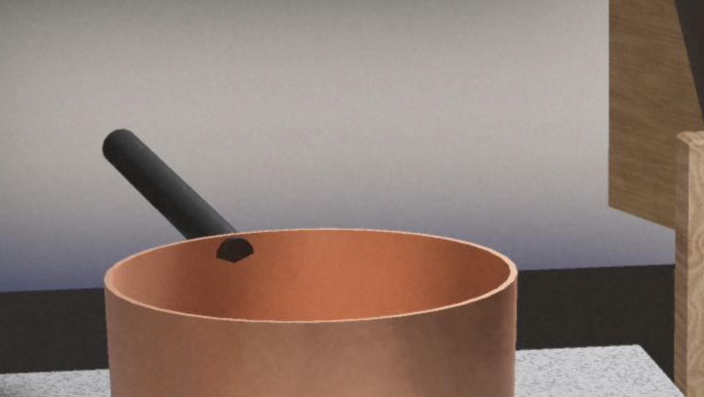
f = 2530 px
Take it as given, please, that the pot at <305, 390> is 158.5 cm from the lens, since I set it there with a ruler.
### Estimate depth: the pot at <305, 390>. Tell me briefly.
Depth: 158.5 cm.

